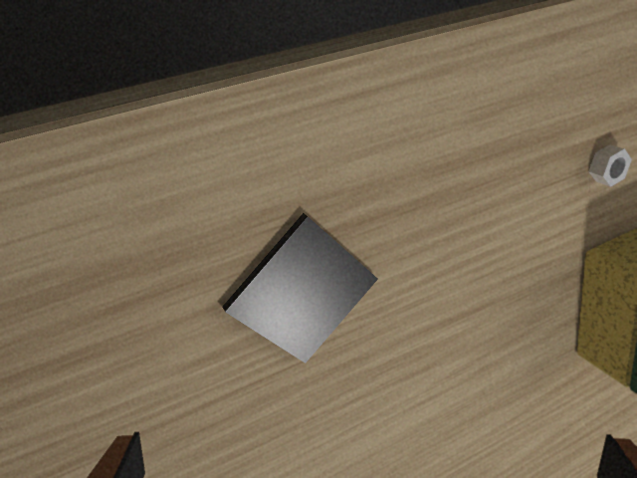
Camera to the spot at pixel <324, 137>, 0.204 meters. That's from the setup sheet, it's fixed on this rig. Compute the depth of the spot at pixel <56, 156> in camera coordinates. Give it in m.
0.167 meters

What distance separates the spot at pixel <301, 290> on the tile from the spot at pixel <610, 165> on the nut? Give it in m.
0.166 meters

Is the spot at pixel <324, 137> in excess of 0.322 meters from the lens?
Nope

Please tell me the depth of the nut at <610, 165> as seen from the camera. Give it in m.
0.267 meters

